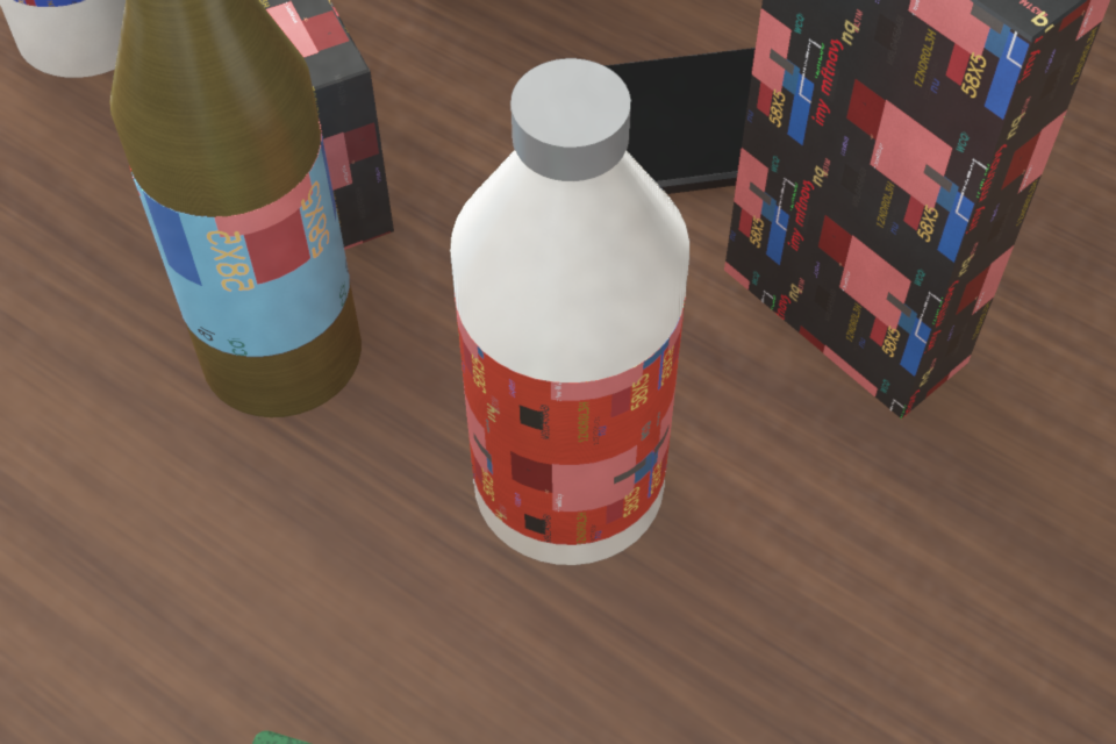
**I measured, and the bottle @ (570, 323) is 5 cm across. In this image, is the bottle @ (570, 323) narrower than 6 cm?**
Yes.

